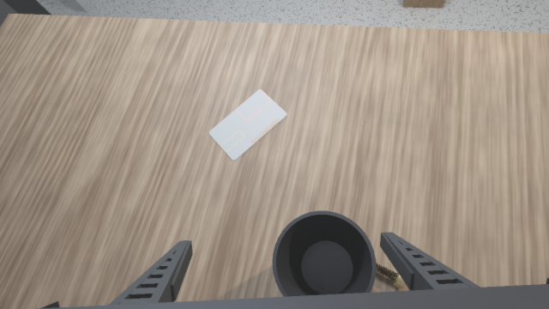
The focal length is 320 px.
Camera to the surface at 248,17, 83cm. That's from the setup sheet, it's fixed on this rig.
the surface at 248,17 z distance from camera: 83cm
